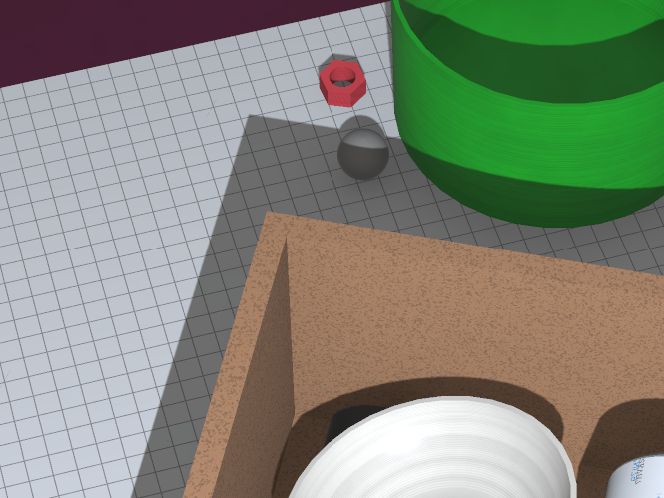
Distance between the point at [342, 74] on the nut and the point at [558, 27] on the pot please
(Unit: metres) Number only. 0.14
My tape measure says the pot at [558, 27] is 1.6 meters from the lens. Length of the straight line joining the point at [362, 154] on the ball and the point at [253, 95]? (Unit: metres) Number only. 0.1
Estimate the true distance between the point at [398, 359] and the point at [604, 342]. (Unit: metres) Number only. 0.12
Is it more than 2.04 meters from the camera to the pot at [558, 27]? No
